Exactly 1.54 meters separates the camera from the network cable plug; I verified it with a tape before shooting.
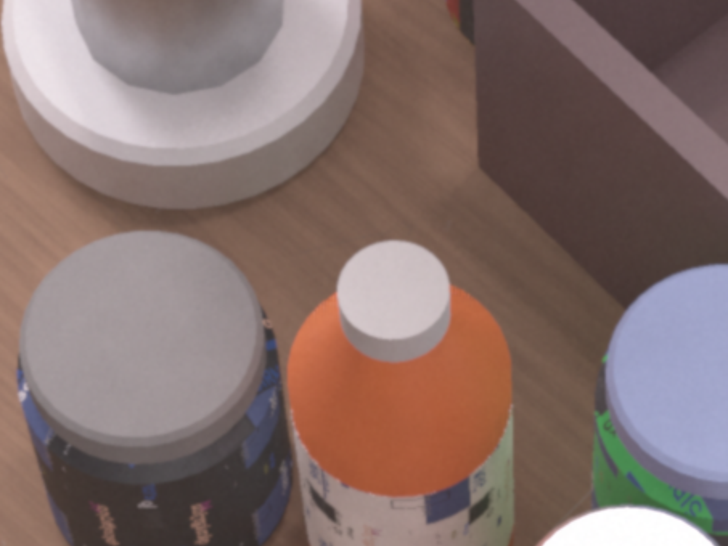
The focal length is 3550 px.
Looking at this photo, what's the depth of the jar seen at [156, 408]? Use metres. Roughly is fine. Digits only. 1
